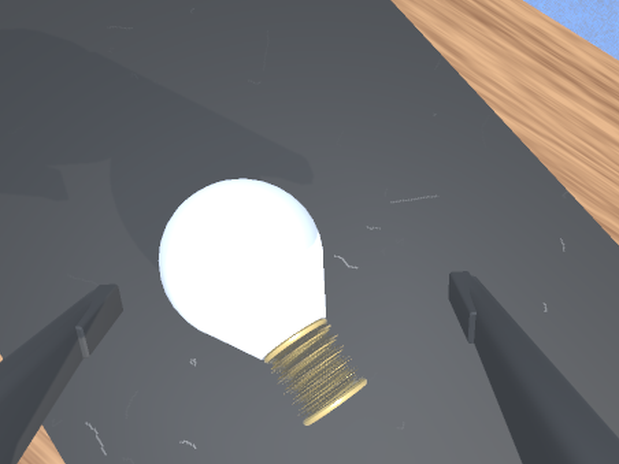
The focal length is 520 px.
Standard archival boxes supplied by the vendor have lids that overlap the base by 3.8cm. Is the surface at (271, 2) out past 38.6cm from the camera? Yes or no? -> no
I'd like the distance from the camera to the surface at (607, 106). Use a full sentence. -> The surface at (607, 106) sits 23.5cm from the camera.
